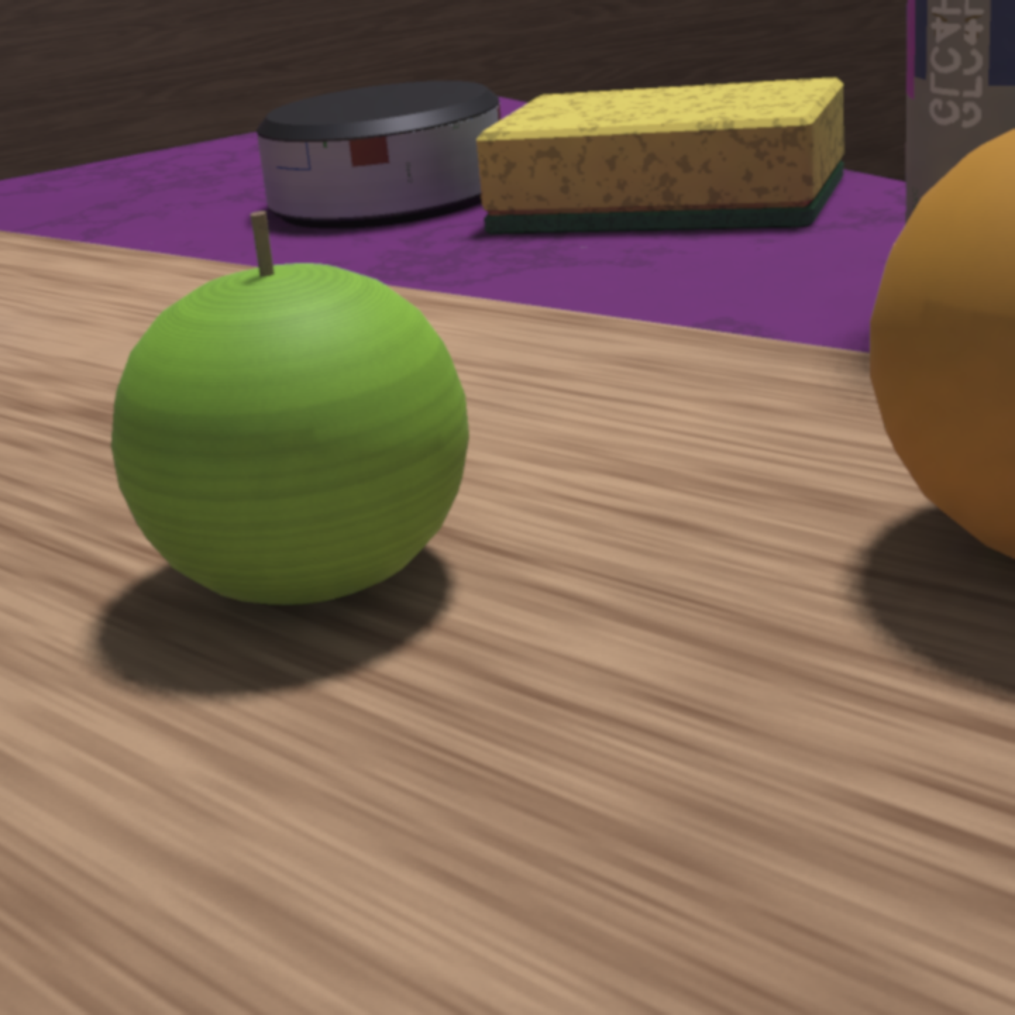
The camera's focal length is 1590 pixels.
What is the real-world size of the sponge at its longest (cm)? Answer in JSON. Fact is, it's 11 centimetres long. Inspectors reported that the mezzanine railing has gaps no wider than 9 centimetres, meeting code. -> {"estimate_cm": 11}
